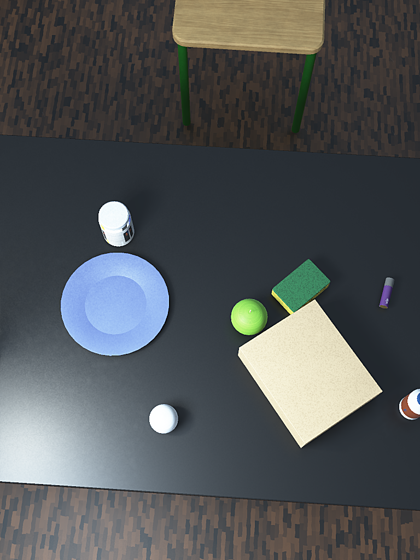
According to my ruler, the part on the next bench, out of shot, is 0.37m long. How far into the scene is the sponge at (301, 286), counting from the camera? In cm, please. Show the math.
Actual size ≈ 7.3 cm
Opposite edges: (289, 274), (311, 300)
Apparent size = √((311 - 289)² + (300 - 274)²) = 34 px
Focal length ≈ 710 px
Depth = focal length · actual size / apparent size = 710 · 7.3 / 34 = 152.4 cm
